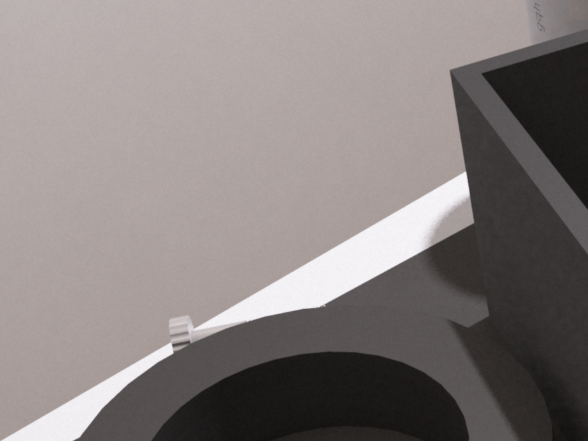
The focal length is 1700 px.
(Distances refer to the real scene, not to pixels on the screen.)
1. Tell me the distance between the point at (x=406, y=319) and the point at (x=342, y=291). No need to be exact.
0.06 m
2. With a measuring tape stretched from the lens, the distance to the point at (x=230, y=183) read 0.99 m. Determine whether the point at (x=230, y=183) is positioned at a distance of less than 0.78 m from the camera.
no
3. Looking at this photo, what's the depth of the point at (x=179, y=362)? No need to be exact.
0.45 m
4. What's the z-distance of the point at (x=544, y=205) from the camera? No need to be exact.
0.39 m
